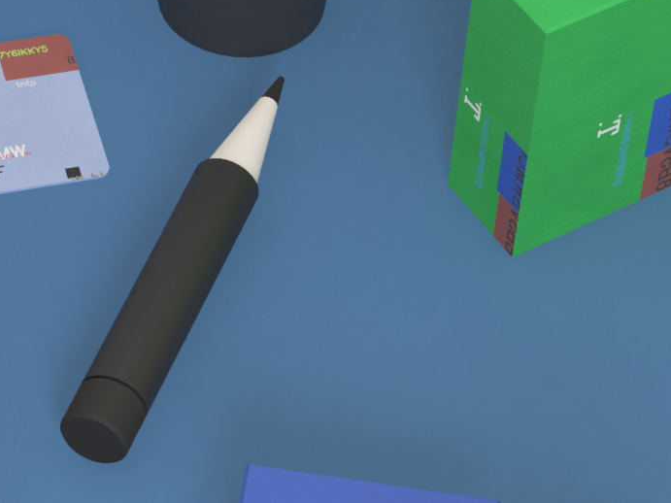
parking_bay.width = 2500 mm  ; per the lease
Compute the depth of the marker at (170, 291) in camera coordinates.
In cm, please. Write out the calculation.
Physical size ~ 1.8 cm
Edges: (152, 250), (214, 283)
Size in the image = sqrt((214 - 152)**2 + (283 - 250)**2) = 70 px
Focal length ~ 3490 px
Distance = focal length * physical size / size in the image = 3490 * 1.8 / 70 = 89.7 cm
